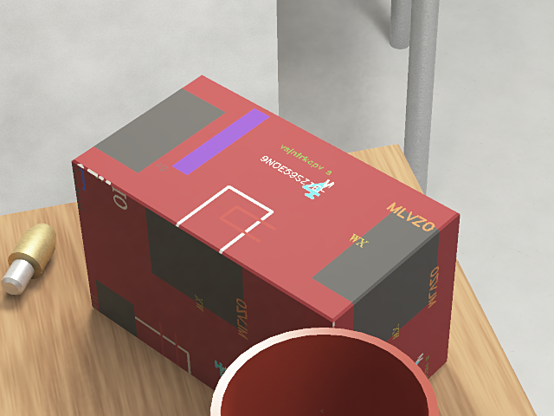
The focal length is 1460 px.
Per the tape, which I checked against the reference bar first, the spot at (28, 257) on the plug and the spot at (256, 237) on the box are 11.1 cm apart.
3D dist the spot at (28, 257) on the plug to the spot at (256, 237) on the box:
11.1 cm
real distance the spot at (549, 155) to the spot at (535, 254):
15 cm
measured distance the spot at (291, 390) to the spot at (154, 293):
7.9 cm
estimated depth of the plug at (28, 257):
50.9 cm
